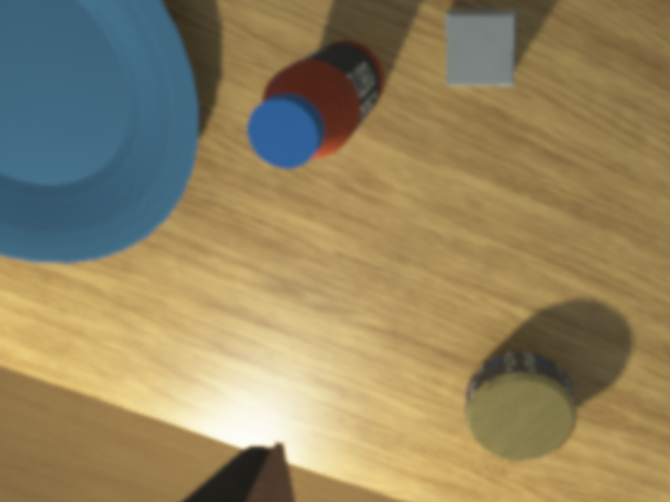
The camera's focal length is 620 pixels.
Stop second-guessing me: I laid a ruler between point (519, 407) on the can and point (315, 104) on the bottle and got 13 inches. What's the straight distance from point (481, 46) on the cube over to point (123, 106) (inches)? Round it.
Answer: I get 11 inches.
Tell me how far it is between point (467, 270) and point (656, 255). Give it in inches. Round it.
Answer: Straight line: 6 inches.
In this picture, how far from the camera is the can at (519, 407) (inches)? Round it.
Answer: The camera is 21 inches from the can at (519, 407).
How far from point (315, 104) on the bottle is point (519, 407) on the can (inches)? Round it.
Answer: Using the given value, 13 inches.
